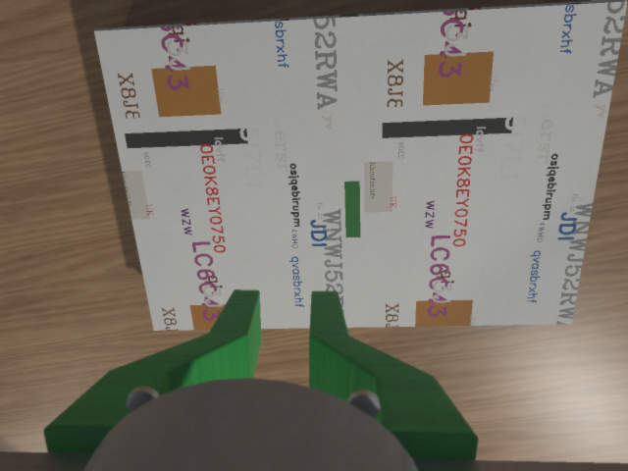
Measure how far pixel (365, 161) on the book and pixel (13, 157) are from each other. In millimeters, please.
About 193 millimeters, straight-line.

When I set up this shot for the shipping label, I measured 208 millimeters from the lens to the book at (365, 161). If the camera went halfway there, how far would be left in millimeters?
It works out to 104 millimeters.

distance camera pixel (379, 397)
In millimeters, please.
Depth: 86 millimeters.

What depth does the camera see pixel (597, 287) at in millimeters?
253 millimeters.

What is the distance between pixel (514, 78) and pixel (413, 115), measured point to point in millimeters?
Straight line: 42 millimeters.

